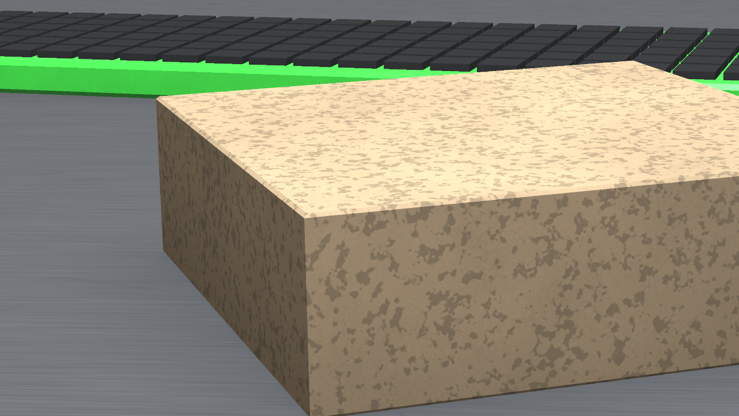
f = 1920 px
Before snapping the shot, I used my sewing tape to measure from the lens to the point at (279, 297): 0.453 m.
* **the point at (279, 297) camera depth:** 0.453 m
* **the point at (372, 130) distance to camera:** 0.516 m
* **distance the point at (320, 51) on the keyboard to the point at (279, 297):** 0.401 m
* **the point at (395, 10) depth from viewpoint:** 1.104 m
